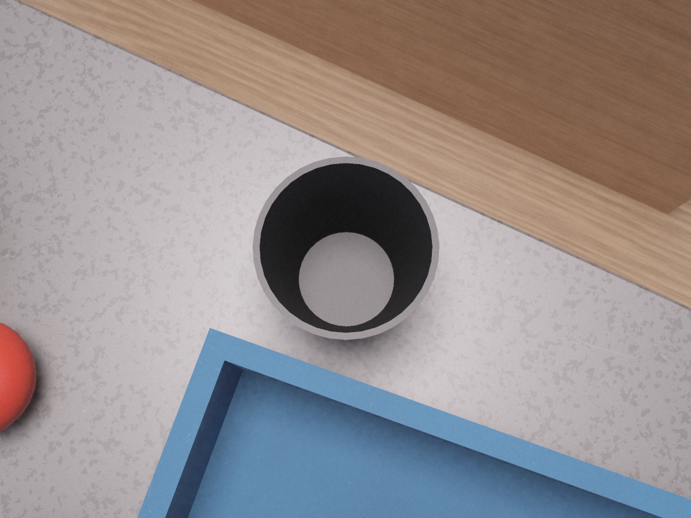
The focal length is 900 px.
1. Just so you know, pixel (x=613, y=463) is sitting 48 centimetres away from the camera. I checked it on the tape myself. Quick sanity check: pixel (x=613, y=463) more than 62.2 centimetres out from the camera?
no
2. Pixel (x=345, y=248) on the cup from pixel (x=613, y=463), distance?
18.4 centimetres
